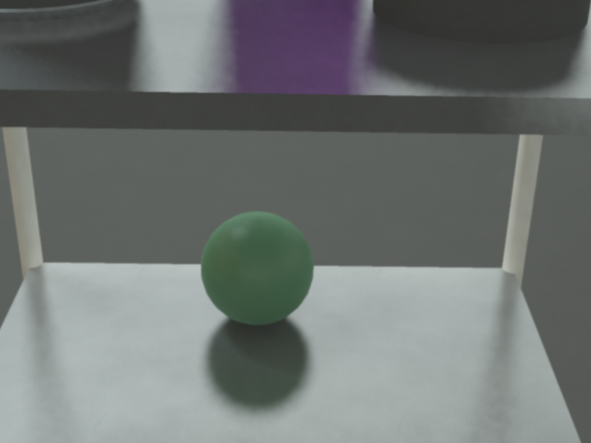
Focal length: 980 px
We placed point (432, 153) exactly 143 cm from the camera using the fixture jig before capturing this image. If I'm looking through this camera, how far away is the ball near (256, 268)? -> roughly 55.3 cm
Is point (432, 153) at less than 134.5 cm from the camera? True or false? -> false
